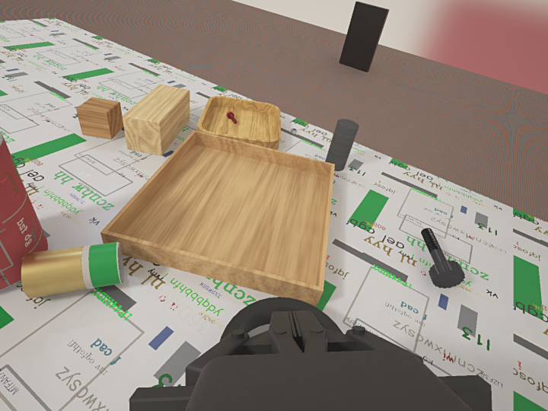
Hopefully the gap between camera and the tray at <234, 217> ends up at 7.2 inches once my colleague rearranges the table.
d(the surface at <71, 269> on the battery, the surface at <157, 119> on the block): 8.3 inches.
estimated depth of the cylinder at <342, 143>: 16.4 inches.
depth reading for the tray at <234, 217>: 13.2 inches.
